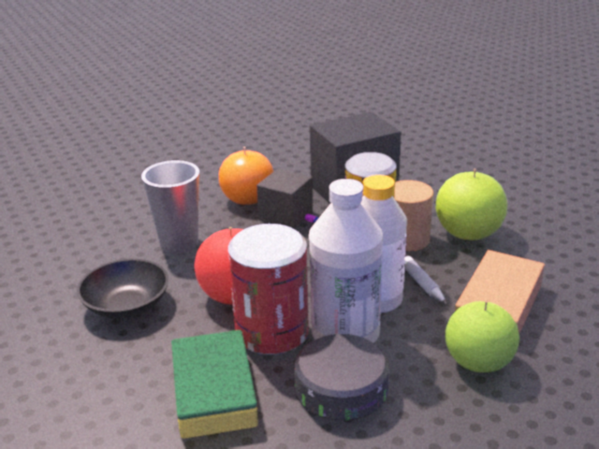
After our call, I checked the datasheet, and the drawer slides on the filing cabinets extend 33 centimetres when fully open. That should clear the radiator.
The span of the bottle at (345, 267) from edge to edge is 7 centimetres.
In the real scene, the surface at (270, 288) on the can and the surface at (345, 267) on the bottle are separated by 7 centimetres, point to point.
